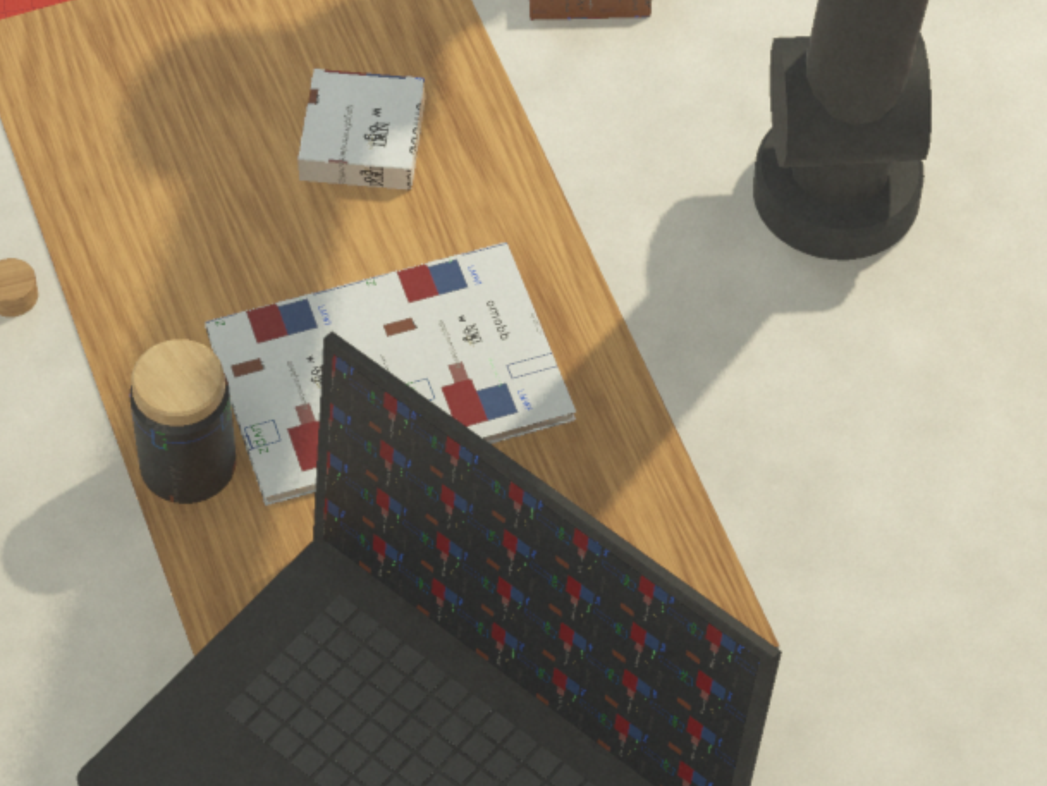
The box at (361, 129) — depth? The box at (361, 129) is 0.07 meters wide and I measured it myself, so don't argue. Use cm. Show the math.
True size = 7.0 cm (from the question)
Endpoints: (304, 124), (417, 134)
Apparent size = sqrt((417 - 304)^2 + (134 - 124)^2) = 113 px
Focal length: about 3490 px
Distance = focal length * true size / apparent size = 3490 * 7.0 / 113 = 216.2 cm
